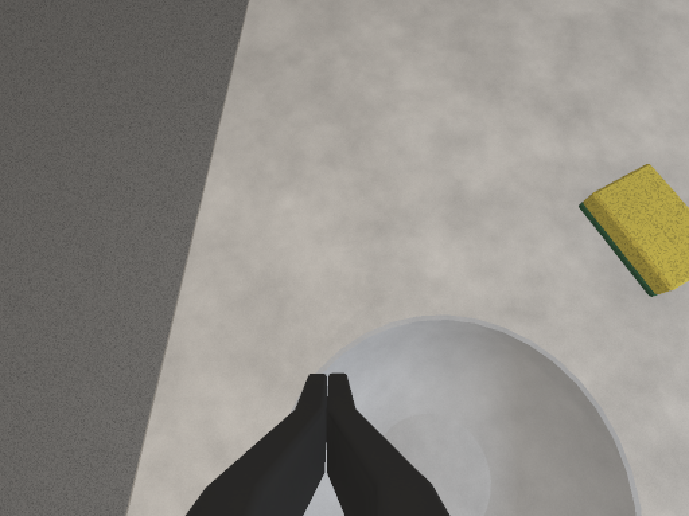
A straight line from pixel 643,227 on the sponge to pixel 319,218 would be 9.7 in long.
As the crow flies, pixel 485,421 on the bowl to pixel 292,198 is 8.7 in.
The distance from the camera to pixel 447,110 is 14.7 in.
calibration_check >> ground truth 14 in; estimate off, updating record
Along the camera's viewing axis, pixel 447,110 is 14 in out.
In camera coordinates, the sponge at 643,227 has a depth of 11.7 in.
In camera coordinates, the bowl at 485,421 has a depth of 10.7 in.
